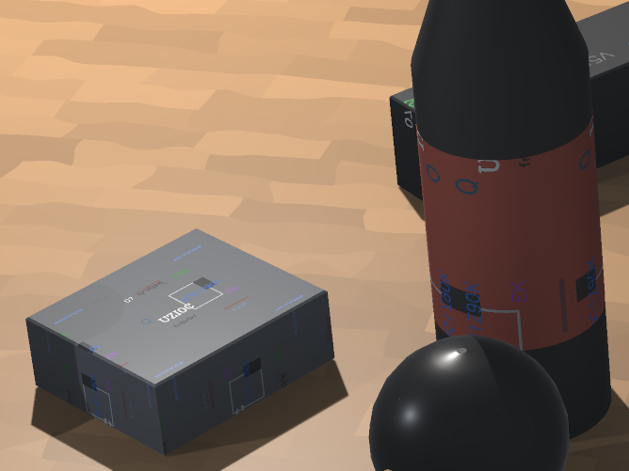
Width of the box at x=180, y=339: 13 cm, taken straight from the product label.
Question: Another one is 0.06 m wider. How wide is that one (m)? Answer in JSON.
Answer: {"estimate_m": 0.19}

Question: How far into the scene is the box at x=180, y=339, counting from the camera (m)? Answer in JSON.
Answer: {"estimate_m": 1.78}

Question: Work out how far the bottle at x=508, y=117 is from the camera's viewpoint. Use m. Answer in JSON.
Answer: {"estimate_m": 1.66}

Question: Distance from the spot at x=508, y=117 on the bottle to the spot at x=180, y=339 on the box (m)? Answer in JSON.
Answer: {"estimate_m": 0.23}

